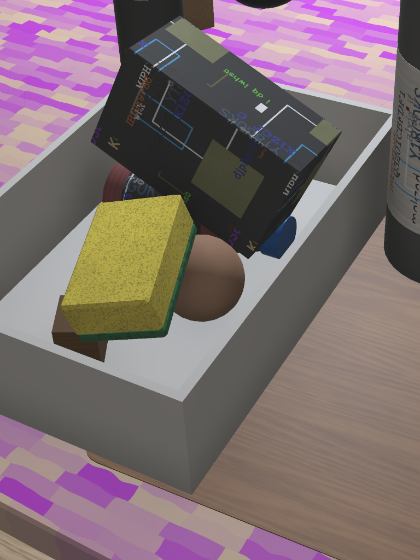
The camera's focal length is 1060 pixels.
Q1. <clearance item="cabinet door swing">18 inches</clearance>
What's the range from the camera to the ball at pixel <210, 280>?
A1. approx. 25.6 inches

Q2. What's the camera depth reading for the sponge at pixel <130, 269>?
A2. approx. 24.1 inches

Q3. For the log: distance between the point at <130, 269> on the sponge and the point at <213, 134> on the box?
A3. approx. 3.7 inches

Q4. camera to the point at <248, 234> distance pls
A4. approx. 25.8 inches

